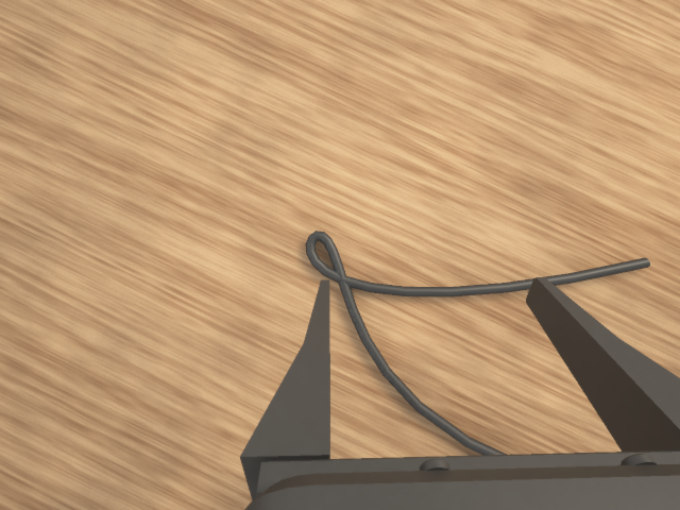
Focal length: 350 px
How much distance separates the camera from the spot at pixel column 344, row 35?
21.2 centimetres
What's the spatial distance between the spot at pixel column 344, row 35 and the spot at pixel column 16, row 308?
25.1 centimetres
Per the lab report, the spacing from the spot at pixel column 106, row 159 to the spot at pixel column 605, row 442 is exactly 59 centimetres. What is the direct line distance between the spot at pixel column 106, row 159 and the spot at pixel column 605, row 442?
59 centimetres
